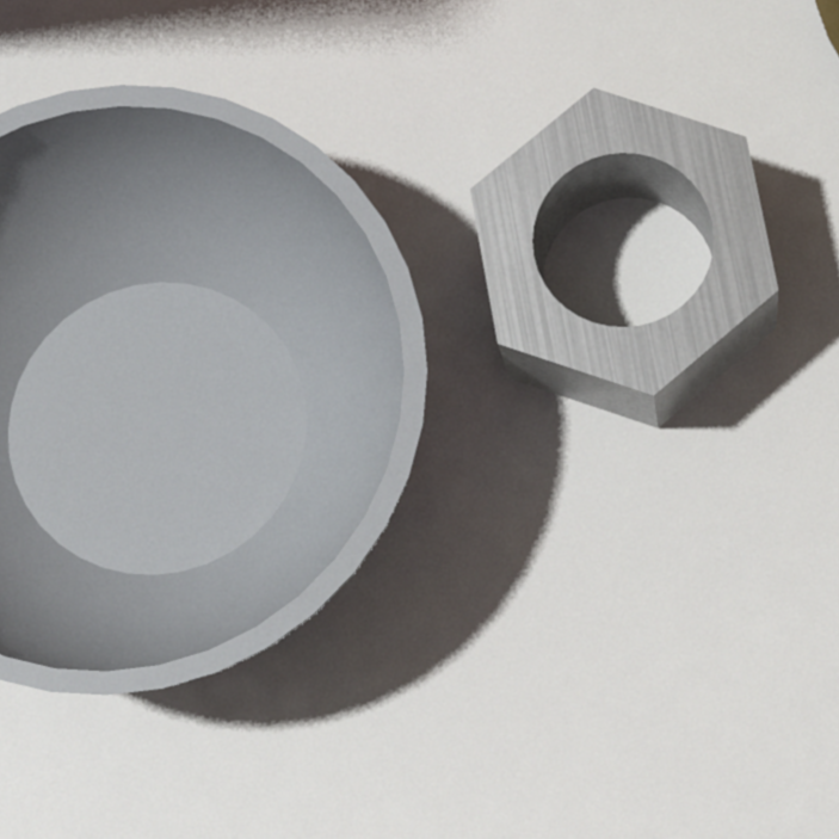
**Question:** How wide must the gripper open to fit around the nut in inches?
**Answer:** 1.5

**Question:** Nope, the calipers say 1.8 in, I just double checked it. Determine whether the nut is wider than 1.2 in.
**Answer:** Yes.

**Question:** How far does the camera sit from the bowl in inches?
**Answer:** 17.9

